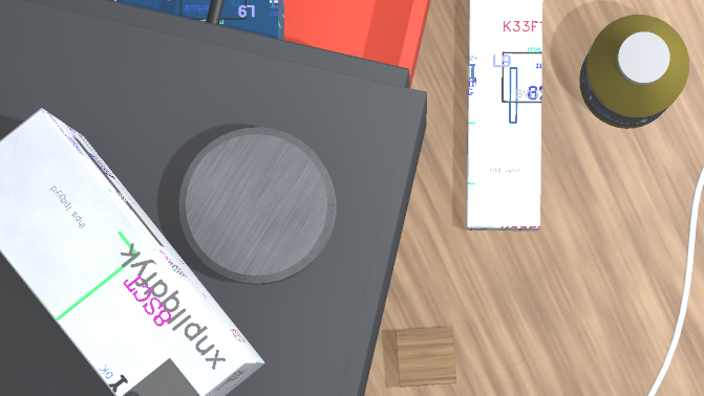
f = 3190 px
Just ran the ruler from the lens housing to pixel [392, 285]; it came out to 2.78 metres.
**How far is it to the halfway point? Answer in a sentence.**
That comes to 1.39 metres.

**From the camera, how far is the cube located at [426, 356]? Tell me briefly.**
2.73 metres from the camera.

